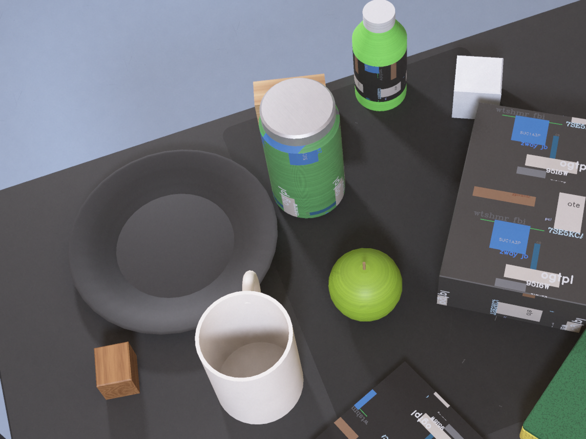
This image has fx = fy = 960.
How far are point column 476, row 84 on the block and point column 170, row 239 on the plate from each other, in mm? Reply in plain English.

About 329 mm.

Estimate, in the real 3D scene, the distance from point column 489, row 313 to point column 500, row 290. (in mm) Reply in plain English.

~48 mm

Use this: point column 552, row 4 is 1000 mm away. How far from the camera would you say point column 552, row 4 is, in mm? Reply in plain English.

The stated value is 1000 mm.

